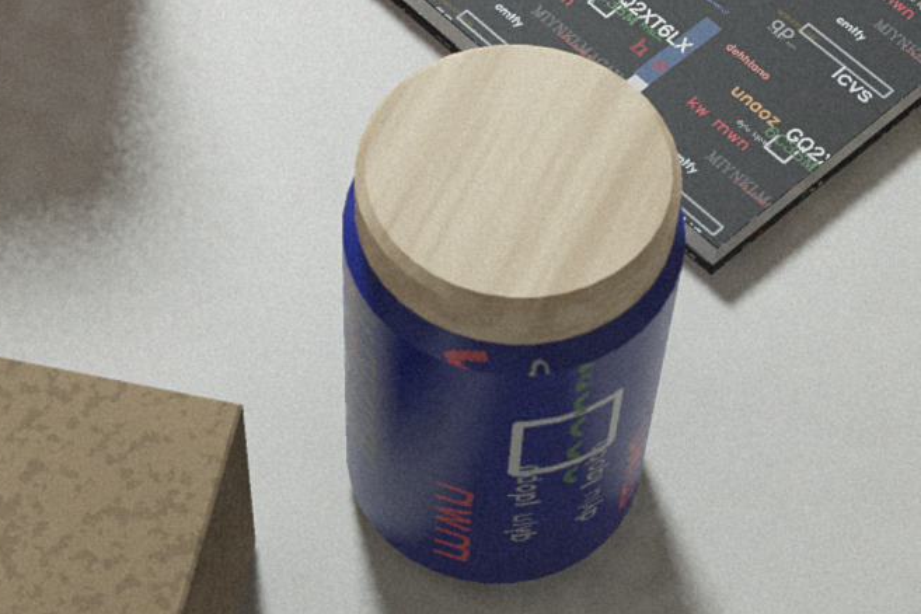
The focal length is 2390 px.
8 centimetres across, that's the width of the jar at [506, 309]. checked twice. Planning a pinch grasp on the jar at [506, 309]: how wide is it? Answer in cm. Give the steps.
True size ≈ 8.0 cm (given)
So the width is 8.0 cm.
